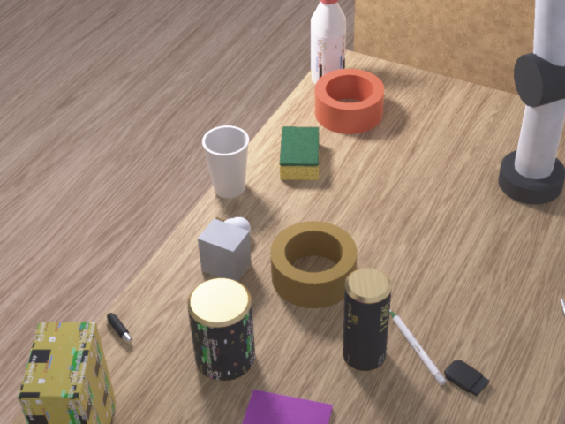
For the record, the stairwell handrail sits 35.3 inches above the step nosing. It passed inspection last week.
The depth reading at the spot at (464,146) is 56.3 inches.
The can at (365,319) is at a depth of 41.4 inches.
